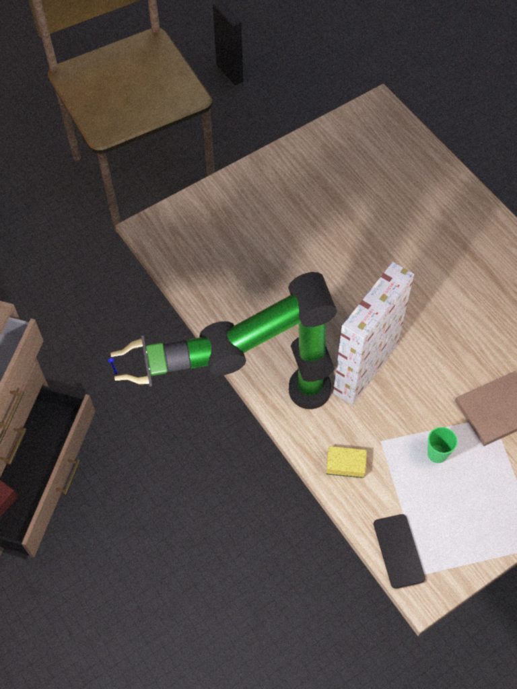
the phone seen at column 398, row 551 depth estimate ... 2.13 m
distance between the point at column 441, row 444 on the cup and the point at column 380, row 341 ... 0.28 m
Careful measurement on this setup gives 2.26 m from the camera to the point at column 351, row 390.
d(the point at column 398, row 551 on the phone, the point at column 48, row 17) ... 2.05 m
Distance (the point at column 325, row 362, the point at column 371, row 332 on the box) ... 0.13 m
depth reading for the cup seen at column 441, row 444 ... 2.25 m
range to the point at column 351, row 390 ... 2.26 m
